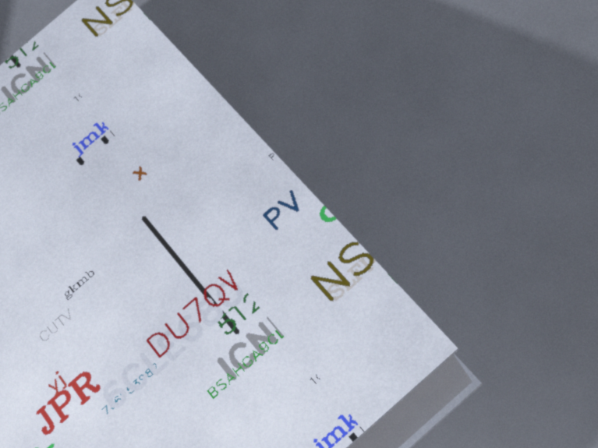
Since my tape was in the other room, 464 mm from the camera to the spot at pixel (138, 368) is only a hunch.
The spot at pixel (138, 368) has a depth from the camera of 362 mm.
